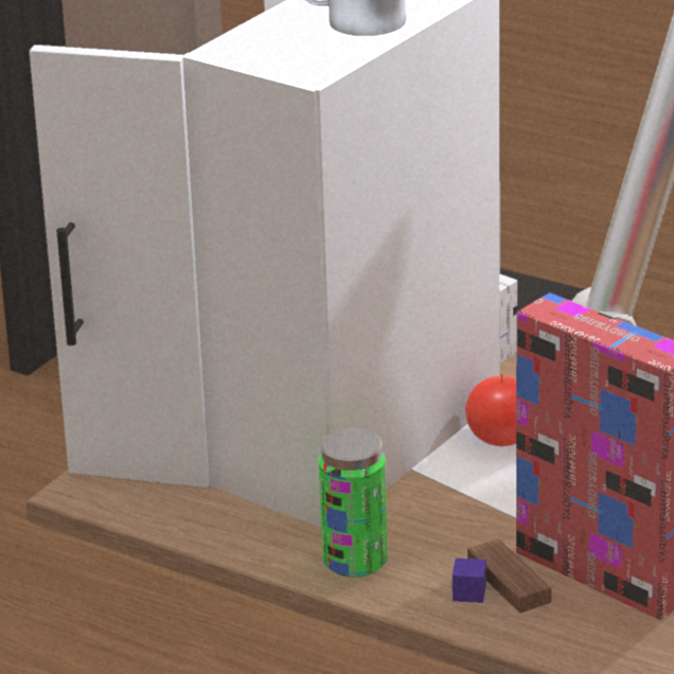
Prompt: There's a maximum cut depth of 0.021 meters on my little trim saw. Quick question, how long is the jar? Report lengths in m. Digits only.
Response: 0.15

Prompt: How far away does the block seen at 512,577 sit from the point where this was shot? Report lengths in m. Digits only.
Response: 2.63

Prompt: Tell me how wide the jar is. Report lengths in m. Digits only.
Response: 0.07

